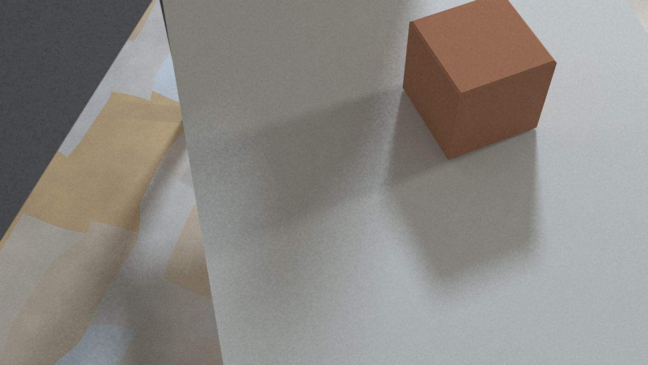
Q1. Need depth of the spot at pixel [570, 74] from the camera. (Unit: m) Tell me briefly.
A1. Around 0.372m.

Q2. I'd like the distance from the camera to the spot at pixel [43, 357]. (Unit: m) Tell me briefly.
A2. Looks like 0.703m.

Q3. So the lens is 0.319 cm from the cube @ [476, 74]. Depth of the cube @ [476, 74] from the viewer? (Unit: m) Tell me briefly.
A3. About 0.319m, going by the photo. Is 0.319 cm a typo?

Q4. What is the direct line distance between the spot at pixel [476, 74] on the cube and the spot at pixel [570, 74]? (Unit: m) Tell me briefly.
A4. Estimated: 0.071m.

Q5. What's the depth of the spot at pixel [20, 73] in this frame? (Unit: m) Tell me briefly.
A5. 1.713m, roughly.

